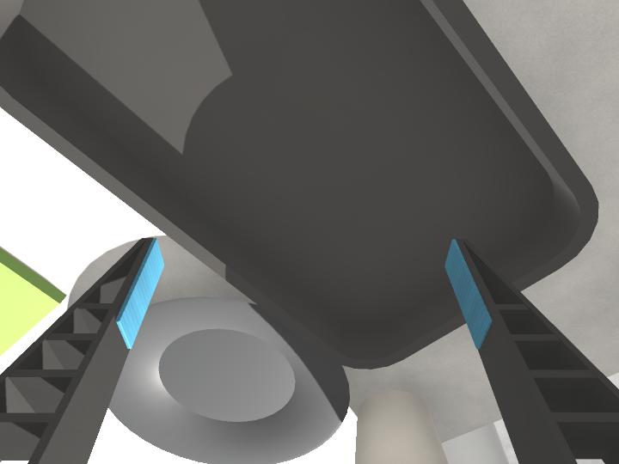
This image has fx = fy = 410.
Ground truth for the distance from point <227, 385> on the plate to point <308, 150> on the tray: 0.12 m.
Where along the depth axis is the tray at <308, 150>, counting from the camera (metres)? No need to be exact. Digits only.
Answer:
0.13
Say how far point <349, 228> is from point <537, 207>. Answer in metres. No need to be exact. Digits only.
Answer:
0.06
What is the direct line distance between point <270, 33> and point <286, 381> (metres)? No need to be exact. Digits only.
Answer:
0.14
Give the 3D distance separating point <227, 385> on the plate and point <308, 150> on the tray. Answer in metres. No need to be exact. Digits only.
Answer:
0.12
